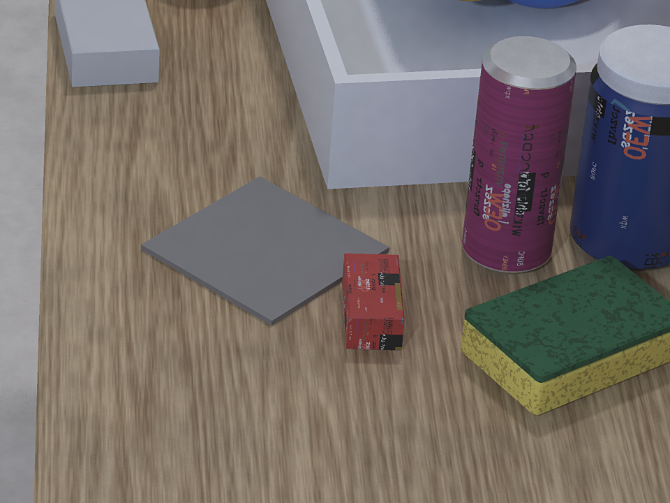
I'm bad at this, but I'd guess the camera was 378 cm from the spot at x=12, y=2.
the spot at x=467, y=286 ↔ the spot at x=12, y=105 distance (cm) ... 144
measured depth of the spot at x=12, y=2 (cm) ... 309
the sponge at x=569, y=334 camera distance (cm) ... 148
